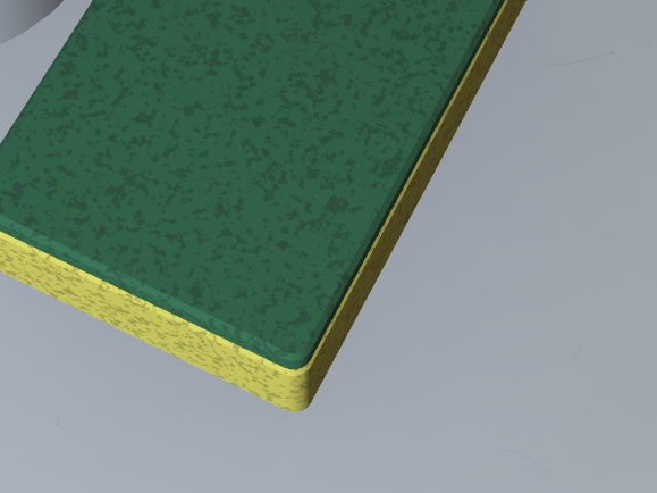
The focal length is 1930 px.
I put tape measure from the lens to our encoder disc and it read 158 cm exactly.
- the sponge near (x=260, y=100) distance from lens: 33.4 cm
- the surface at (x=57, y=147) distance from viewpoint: 33 cm
